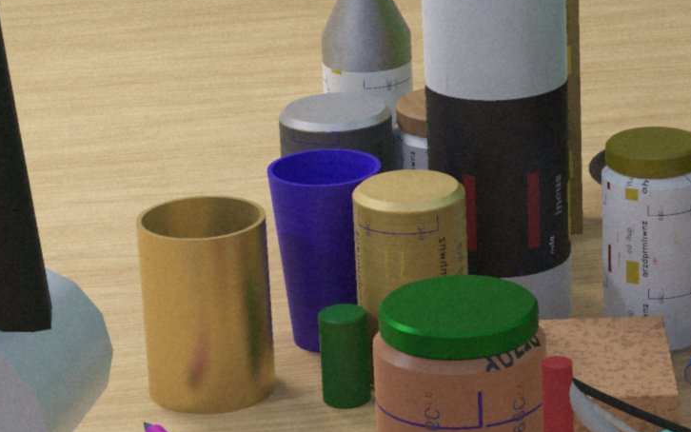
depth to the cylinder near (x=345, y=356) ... 5 feet.
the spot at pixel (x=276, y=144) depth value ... 7 feet.
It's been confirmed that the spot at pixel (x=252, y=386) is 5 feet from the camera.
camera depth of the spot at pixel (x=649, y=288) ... 5 feet.
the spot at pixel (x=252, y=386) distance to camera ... 5 feet.
